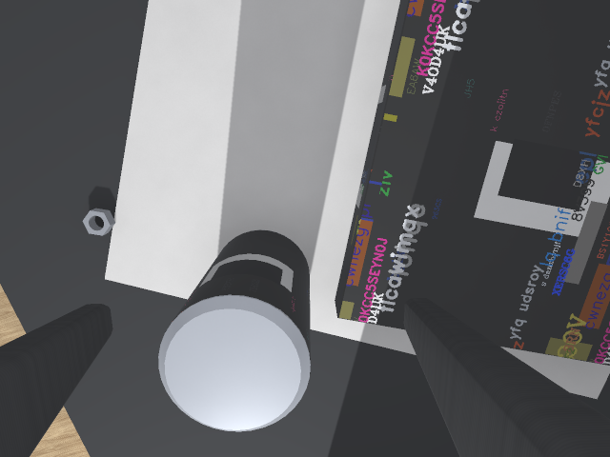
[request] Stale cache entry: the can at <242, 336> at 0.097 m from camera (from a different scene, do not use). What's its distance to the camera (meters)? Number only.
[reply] 0.173
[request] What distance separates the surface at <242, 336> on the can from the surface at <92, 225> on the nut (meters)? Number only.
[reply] 0.168
